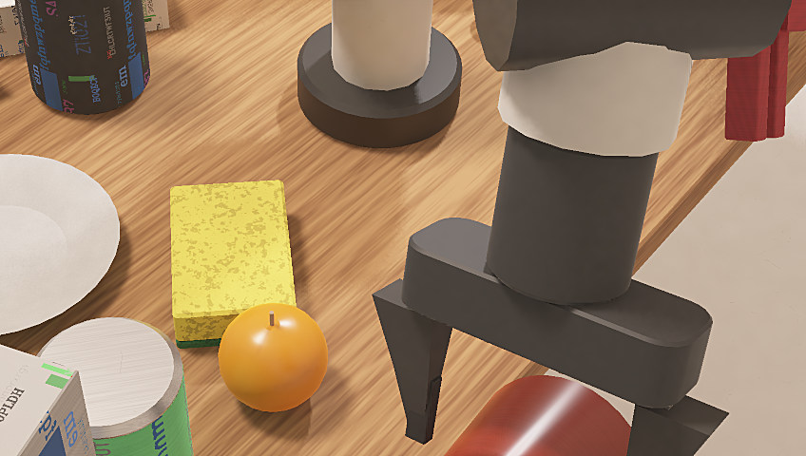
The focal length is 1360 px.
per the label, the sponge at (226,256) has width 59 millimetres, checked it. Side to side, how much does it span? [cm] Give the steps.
Actual span = 5.9 cm (as stated)
There's nothing to calculate: the width is 5.9 cm.
